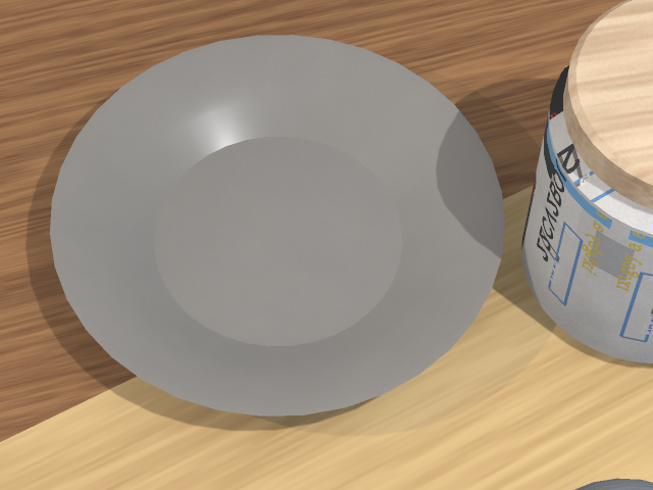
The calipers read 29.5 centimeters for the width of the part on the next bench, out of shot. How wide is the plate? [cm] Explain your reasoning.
Depth ~ 56.2 cm
Opposite edges: (50, 225), (504, 225)
Size in pixels = 504 - 50 = 454 px
Focal length ~ 1730 px
True size = depth * size in pixels / focal length = 56.2 * 454 / 1730 = 14.7 cm
